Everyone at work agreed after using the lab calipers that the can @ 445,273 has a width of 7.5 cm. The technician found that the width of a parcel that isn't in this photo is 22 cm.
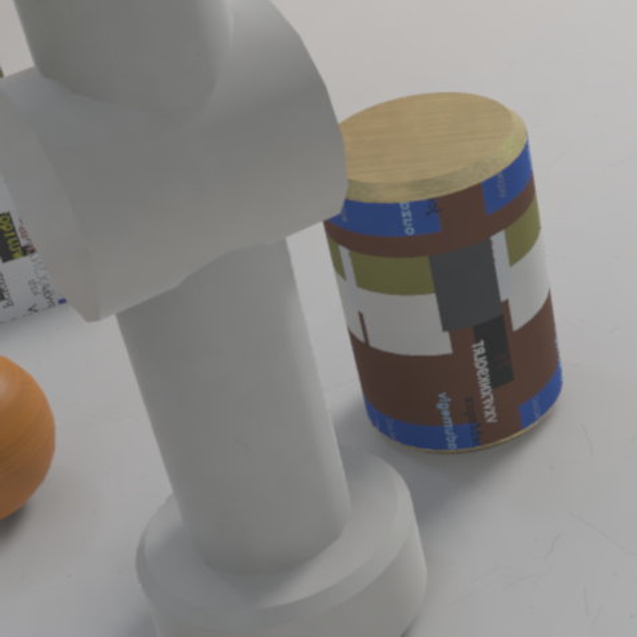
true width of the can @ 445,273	7.5 cm
